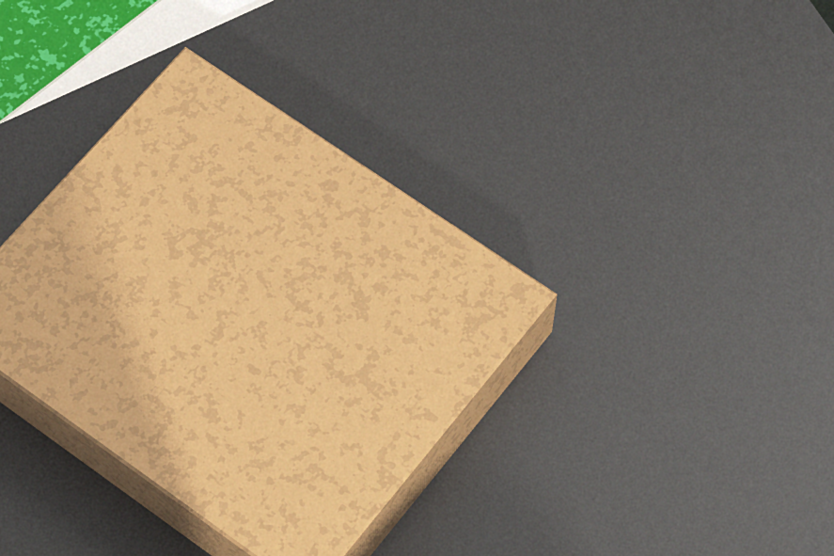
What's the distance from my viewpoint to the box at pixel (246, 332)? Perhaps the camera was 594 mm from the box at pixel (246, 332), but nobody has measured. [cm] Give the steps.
Actual size ≈ 13.7 cm
Endpoints: (55, 186), (441, 466)
Size in the image = sqrt((441 - 55)^2 + (466 - 186)^2) = 477 px
Focal length ≈ 2580 px
Depth = focal length * actual size / size in the image = 2580 * 13.7 / 477 = 74.1 cm
